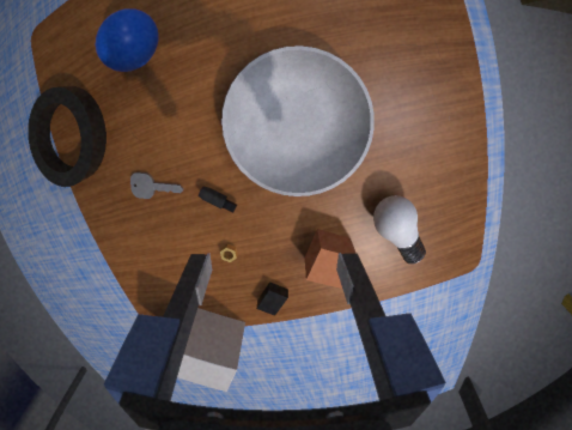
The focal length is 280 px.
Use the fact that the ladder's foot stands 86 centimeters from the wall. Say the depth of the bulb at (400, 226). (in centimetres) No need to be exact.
23 centimeters
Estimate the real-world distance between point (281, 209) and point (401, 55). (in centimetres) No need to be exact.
18 centimeters
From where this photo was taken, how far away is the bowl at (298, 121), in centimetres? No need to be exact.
23 centimeters
